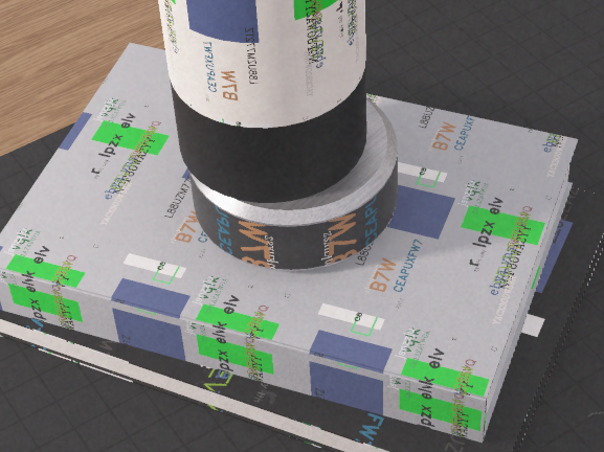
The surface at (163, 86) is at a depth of 27 in.
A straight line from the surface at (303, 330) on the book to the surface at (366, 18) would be 10 in long.
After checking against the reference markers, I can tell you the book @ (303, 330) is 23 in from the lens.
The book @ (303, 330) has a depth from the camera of 23 in.
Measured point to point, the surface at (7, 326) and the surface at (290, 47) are 8 in apart.
